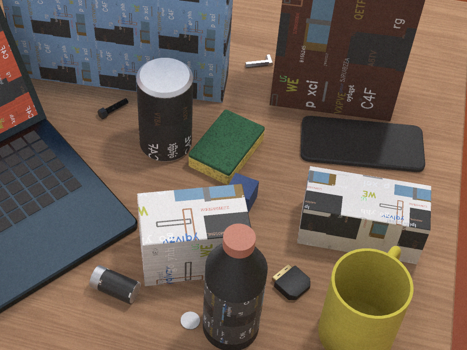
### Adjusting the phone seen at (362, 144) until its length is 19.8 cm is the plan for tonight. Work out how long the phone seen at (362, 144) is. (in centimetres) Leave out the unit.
15.3

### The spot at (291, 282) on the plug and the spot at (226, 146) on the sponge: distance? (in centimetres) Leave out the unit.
19.6

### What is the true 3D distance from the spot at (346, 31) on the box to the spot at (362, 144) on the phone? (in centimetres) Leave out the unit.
15.1

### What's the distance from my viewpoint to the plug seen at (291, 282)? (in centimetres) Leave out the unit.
91

